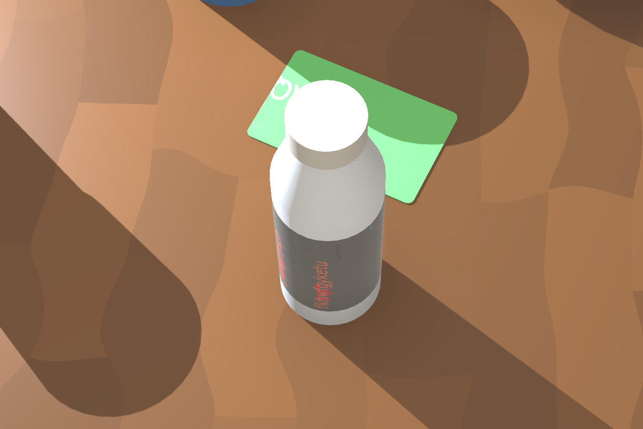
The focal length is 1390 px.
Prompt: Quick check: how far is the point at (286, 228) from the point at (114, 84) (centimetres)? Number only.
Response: 16.8

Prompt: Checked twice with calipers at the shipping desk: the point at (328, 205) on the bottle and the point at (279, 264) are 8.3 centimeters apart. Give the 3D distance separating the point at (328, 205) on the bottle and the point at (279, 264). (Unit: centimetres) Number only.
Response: 8.3

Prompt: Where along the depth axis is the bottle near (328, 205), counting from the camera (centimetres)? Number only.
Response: 51.6

